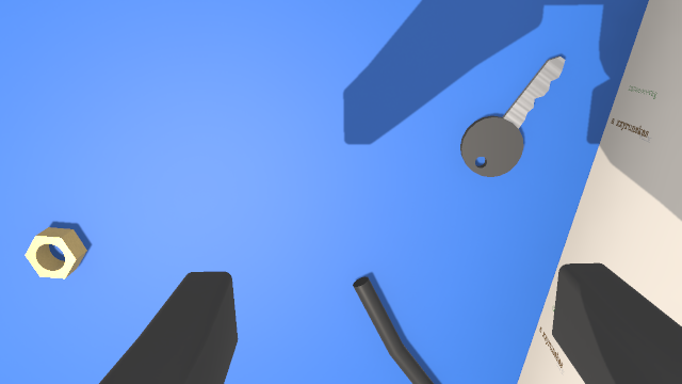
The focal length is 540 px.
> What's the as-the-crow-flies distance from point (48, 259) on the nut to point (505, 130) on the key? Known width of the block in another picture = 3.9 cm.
around 17 cm
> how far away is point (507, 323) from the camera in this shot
around 20.3 cm
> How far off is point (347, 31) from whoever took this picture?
around 17.4 cm
